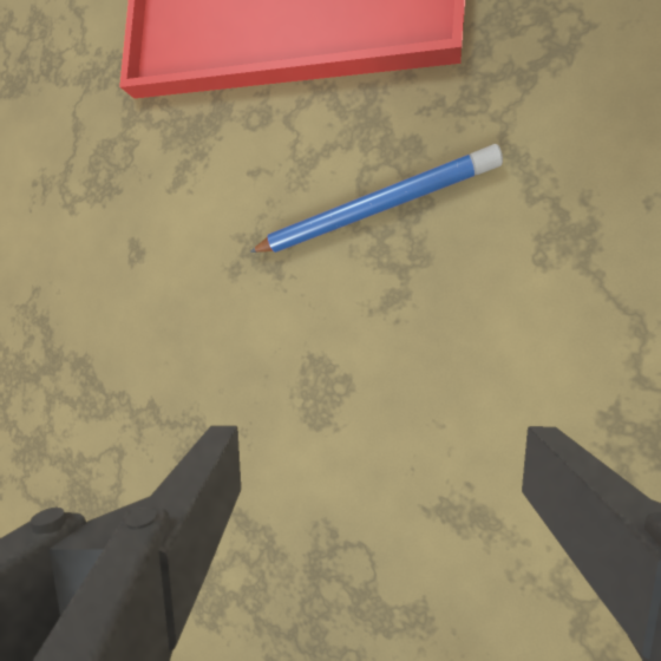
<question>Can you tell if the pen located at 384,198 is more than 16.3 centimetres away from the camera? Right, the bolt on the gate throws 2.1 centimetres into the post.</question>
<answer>yes</answer>
